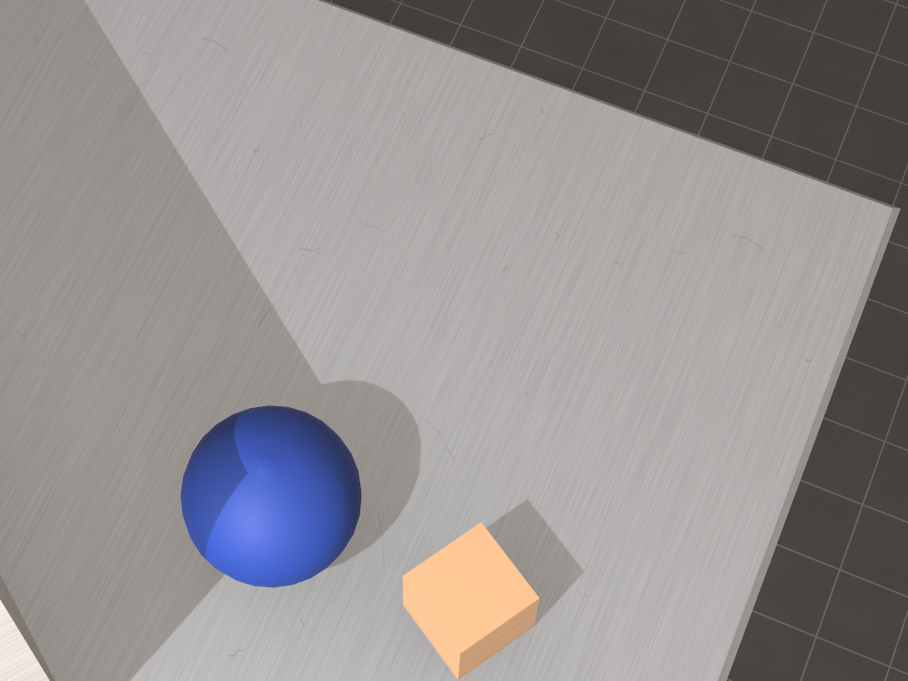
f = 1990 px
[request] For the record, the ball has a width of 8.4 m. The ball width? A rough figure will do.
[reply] About 0.04 m, going by the photo. Is 8.4 m a typo?
